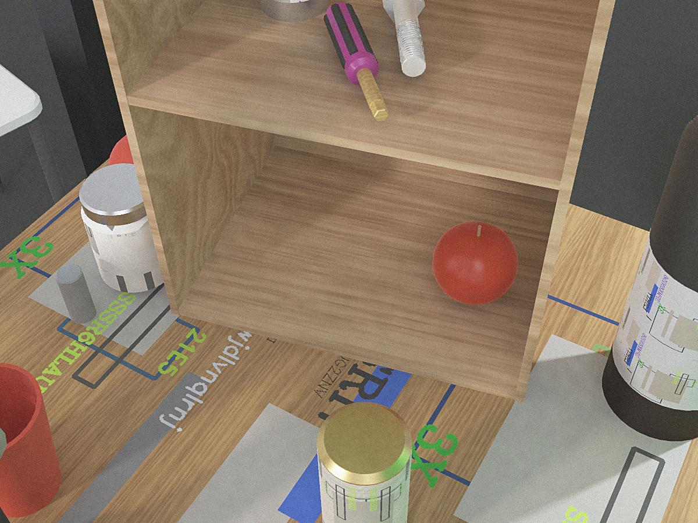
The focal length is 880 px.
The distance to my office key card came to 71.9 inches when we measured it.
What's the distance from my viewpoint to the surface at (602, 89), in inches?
About 93.8 inches
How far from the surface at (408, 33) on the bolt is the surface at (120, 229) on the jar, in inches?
About 10.7 inches
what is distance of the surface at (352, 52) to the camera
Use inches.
About 21.9 inches
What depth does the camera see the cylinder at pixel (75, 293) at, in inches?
About 27.3 inches
